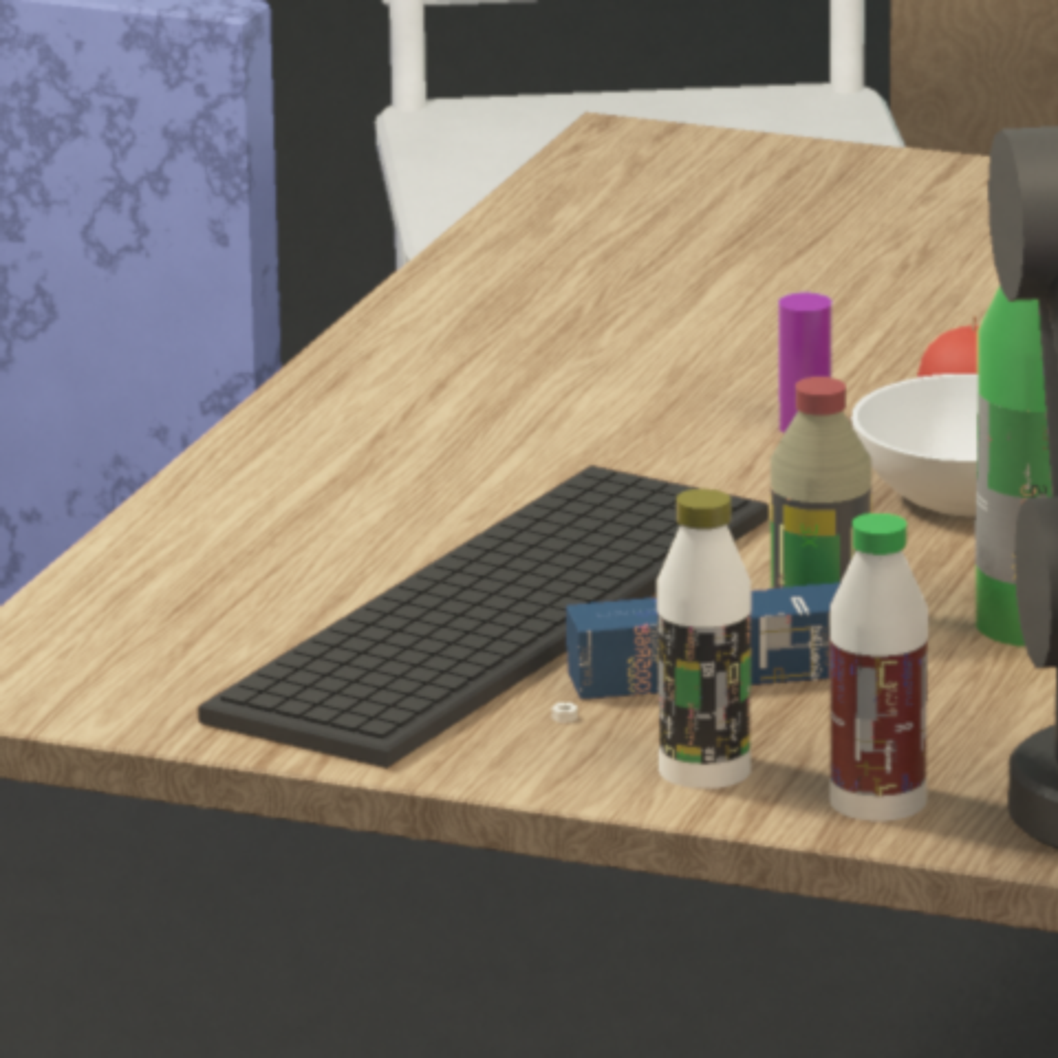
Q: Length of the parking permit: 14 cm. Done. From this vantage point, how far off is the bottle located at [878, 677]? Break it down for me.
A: Real size ≈ 17.4 cm
Edge pixels: (879, 514), (879, 818)
Size in the image = 818 − 514 = 304 px
Focal length ≈ 6760 px
Depth = focal length × real size ÷ size in the image = 6760 × 17.4 ÷ 304 = 386.9 cm
